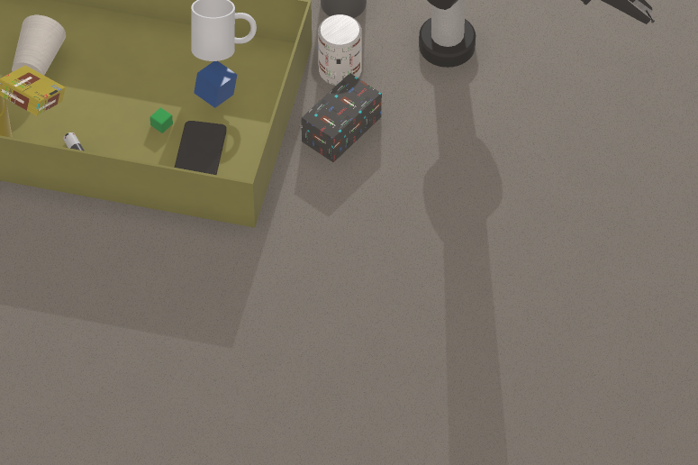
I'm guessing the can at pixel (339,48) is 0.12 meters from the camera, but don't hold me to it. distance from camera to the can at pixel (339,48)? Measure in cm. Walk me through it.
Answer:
True size ≈ 7.3 cm
Edges: (318, 50), (361, 50)
Size in the image = 361 − 318 = 43 px
Focal length ≈ 2780 px
Depth = focal length × true size ÷ size in the image = 2780 × 7.3 ÷ 43 = 472.0 cm
